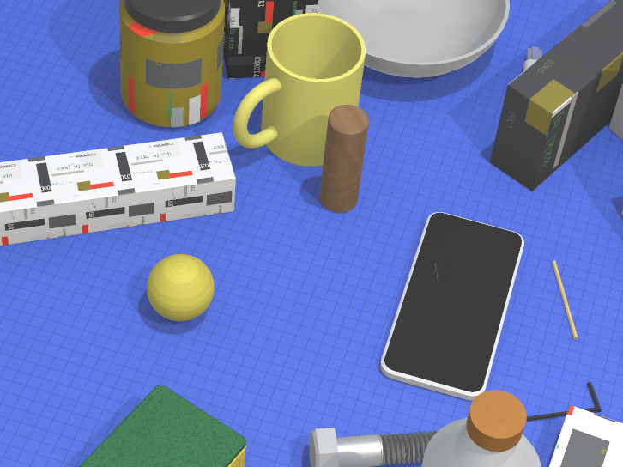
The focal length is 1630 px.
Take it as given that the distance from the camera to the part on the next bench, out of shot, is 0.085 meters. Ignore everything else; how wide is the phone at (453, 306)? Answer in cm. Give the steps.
Depth ≈ 111.0 cm
Edges: (404, 292), (503, 319)
Apparent size = √((503 - 404)² + (319 - 292)²) = 103 px
Real size = depth · apparent size / focal length = 111.0 · 103 / 1630 = 7.0 cm
